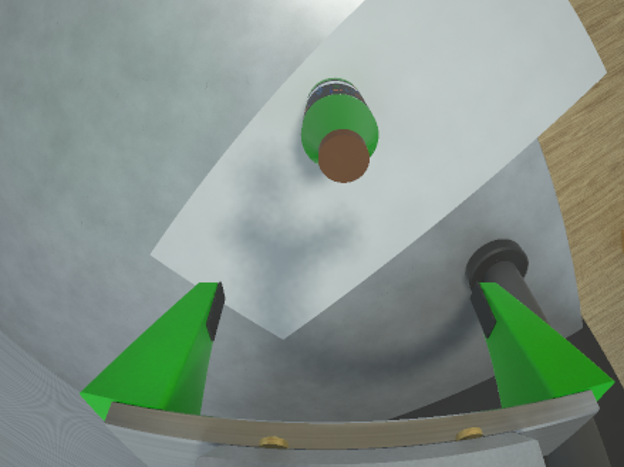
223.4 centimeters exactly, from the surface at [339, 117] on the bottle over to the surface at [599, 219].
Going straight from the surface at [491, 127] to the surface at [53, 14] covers 64.2 centimeters.
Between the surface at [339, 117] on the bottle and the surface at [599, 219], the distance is 223.4 centimeters.
